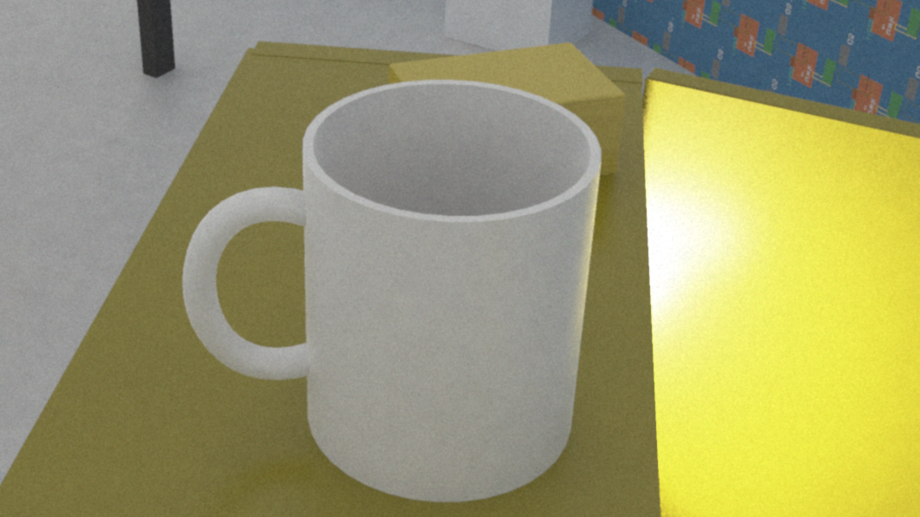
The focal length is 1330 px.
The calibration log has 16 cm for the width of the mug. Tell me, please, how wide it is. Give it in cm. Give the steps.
True span ≈ 16.0 cm (from the question)
There's nothing to calculate: the width is 16.0 cm.
